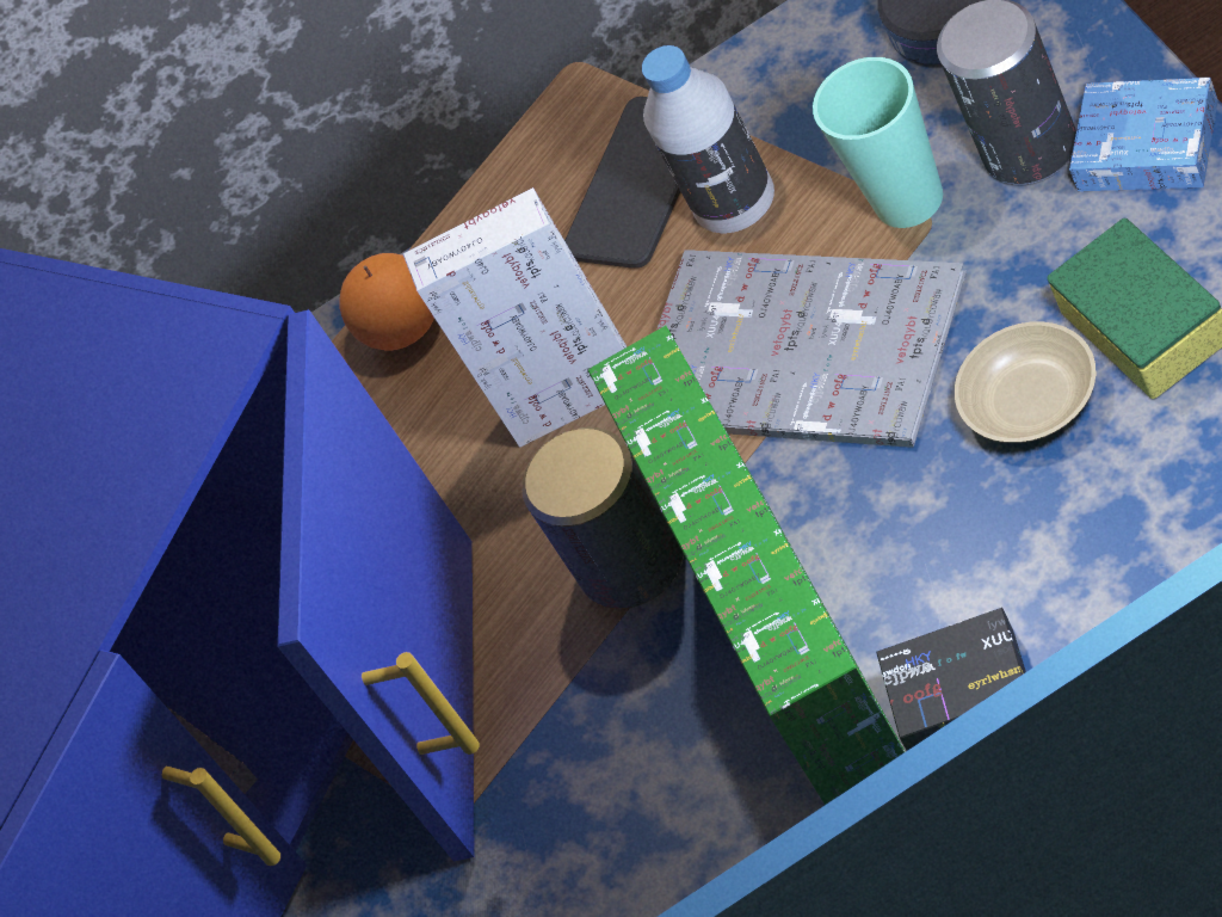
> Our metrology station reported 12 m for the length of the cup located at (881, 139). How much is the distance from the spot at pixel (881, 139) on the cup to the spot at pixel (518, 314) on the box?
26 cm or so.
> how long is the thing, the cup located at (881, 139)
12 m can't be right. It looks like about 12 cm.
